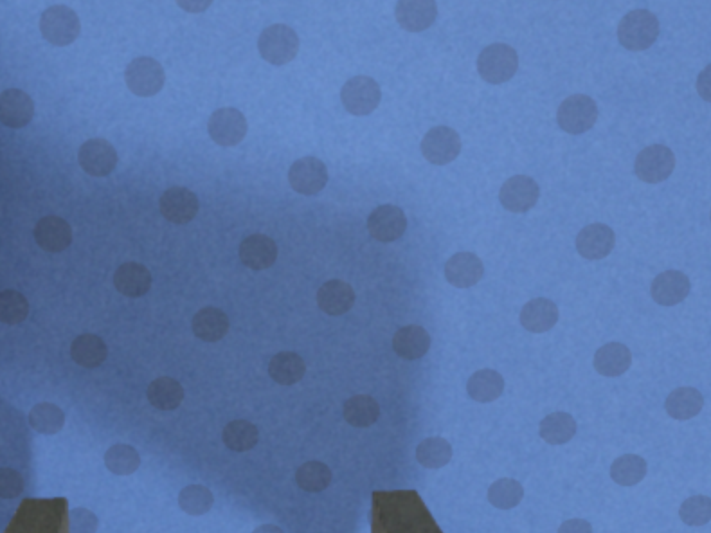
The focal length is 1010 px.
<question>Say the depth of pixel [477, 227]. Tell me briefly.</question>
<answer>121 mm from the camera.</answer>
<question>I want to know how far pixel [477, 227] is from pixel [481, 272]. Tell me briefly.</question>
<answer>Roughly 6 mm in a straight line.</answer>
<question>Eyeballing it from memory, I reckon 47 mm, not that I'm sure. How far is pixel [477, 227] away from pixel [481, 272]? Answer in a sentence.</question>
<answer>They're about 6 mm apart.</answer>
